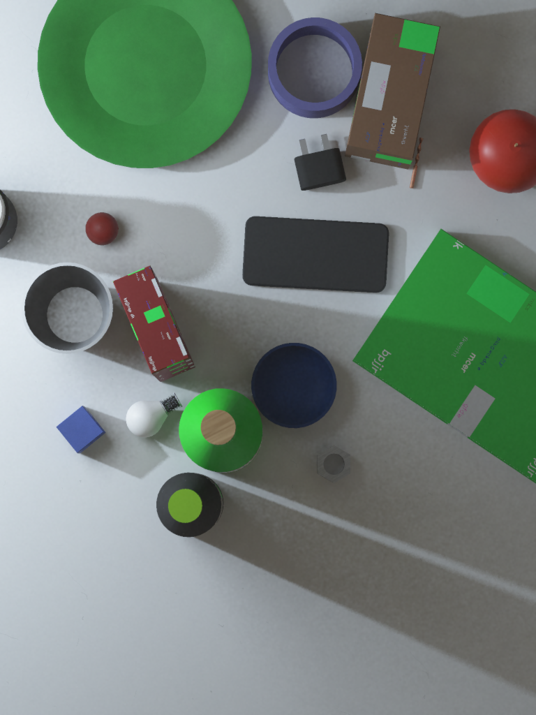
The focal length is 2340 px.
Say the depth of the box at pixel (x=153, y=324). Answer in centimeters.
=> 214
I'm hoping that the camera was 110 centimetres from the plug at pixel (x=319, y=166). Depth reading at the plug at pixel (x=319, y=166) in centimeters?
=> 230
